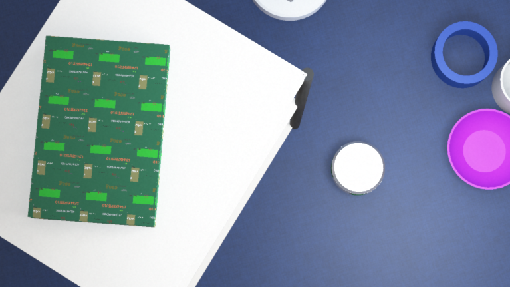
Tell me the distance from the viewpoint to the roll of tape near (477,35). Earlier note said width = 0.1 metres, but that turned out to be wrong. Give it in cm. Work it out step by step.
Real size ≈ 10.9 cm
Edges: (440, 78), (487, 31)
Size in pixels = sqrt((487 - 440)^2 + (78 - 31)^2) = 66 px
Focal length ≈ 1370 px
Depth = focal length * real size / size in pixels = 1370 * 10.9 / 66 = 226.3 cm
